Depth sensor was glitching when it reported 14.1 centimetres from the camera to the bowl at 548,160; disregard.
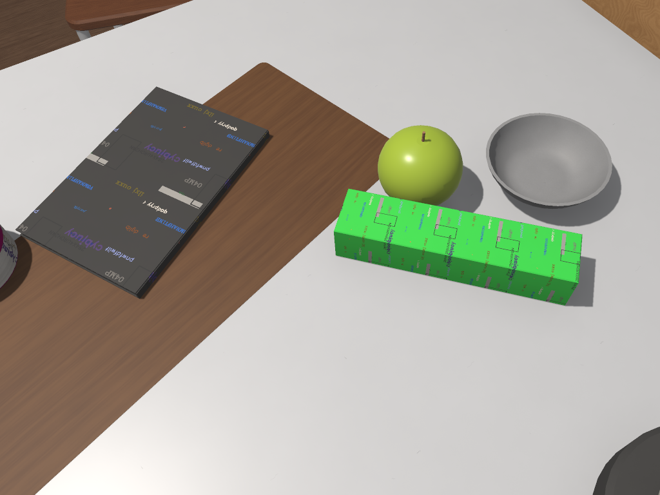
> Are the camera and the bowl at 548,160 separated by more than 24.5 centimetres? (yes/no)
yes
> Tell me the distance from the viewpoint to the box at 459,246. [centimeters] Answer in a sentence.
The camera is 48.3 centimetres from the box at 459,246.
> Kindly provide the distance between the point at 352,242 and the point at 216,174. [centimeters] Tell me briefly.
Straight line: 16.1 centimetres.
